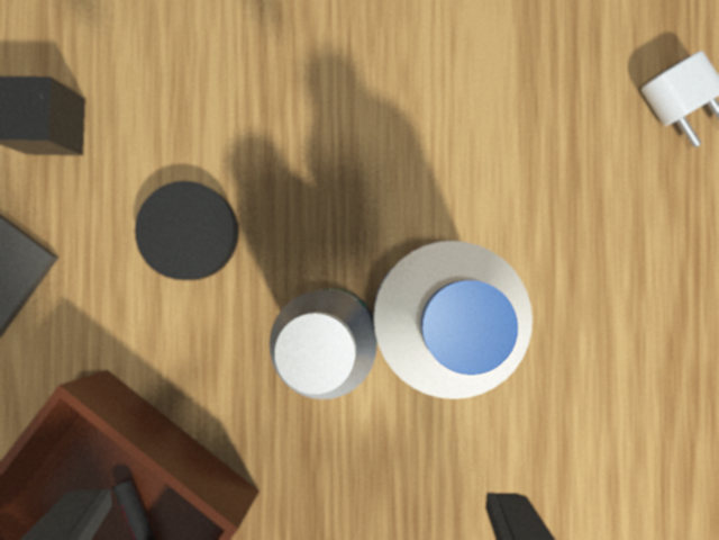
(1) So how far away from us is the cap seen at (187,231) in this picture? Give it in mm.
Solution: about 296 millimeters
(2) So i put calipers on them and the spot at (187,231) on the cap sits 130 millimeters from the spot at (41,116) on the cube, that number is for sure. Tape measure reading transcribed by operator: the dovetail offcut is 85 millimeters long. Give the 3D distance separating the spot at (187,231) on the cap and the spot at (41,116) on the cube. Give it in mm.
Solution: 130 millimeters
